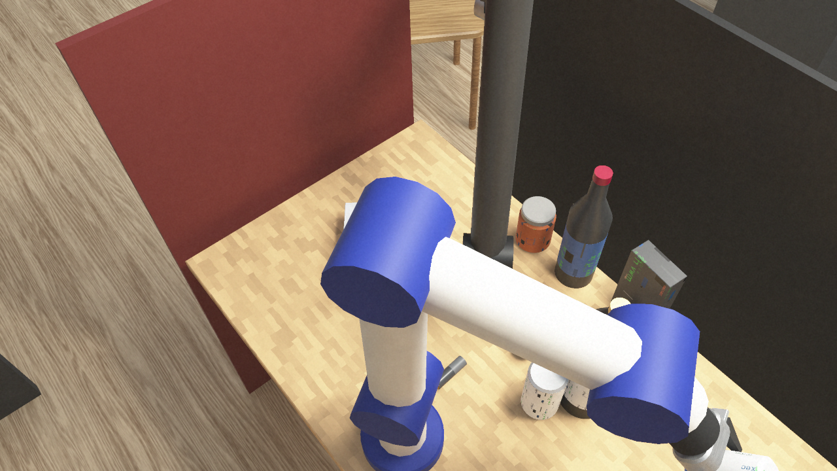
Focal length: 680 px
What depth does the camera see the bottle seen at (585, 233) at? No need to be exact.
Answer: 120 cm.
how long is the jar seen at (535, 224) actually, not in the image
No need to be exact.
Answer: 12 cm.
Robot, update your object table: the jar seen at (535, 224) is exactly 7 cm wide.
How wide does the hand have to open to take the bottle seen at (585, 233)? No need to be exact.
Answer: 8 cm.
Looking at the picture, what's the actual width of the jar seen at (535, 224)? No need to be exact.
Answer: 7 cm.
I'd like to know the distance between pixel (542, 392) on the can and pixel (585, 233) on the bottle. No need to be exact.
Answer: 30 cm.
